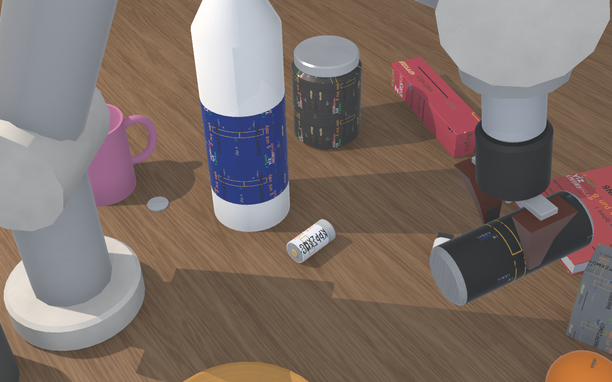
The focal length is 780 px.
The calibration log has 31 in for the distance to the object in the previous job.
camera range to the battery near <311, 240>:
32.4 in
